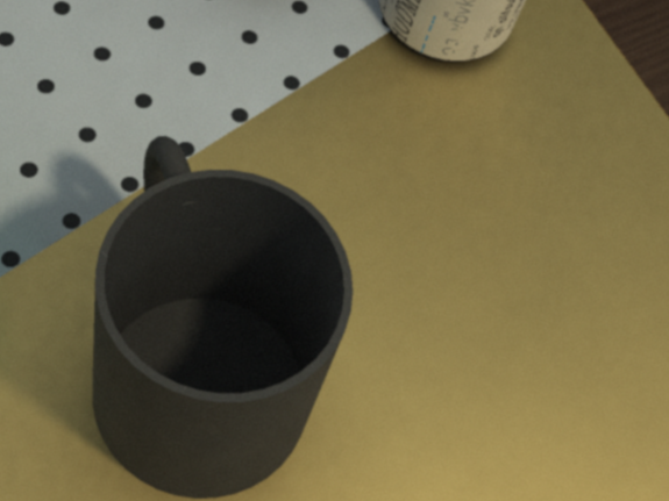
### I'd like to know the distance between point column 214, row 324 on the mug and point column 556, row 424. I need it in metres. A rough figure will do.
0.15m

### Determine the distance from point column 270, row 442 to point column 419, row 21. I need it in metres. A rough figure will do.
0.22m

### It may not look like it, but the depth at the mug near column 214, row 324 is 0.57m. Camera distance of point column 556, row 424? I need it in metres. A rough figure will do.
0.58m

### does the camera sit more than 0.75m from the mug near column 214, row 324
no

